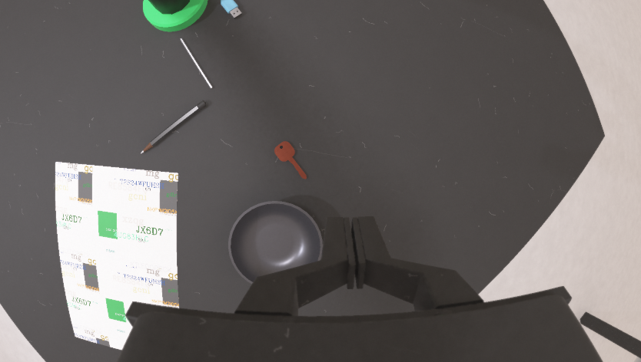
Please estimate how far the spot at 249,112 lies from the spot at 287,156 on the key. Approximately 7.4 centimeters.
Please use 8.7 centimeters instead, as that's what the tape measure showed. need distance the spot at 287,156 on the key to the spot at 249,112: 8.7 centimeters
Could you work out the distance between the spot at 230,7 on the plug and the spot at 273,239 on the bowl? Straight line: 36.6 centimeters.
